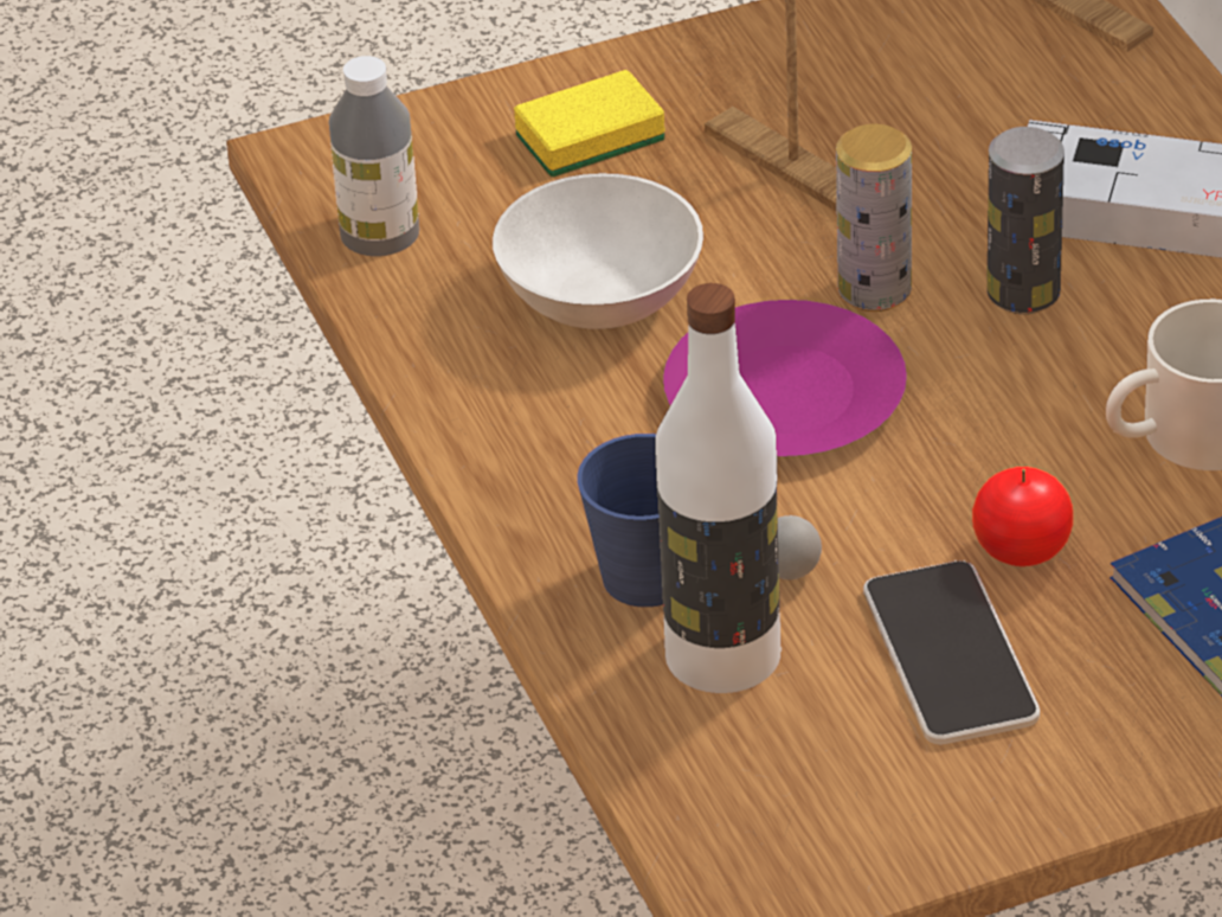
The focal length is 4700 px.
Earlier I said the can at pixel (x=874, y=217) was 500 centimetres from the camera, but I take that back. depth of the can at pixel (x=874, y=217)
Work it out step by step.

Real size ≈ 5.2 cm
Edge pixels: (837, 217), (911, 217)
Apparent size = 911 - 837 = 74 px
Distance from the camera = focal length × real size / apparent size = 4700 × 5.2 / 74 = 330.3 cm
